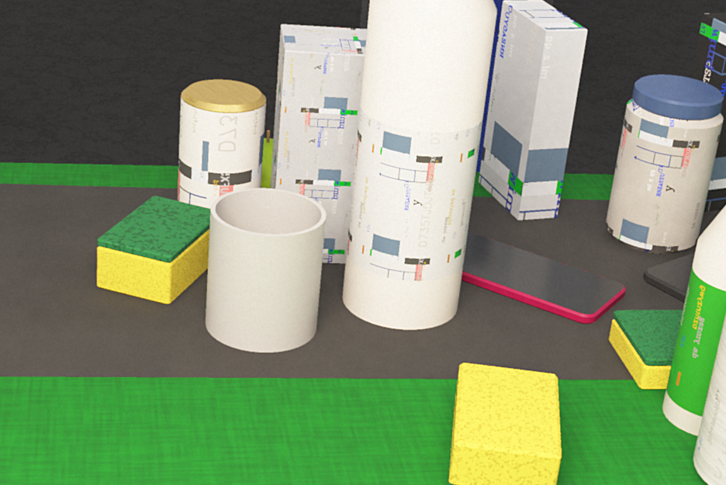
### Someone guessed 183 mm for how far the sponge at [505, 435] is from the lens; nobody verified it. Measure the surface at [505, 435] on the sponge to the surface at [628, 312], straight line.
roughly 227 mm

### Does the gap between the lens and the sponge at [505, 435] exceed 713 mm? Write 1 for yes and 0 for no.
1

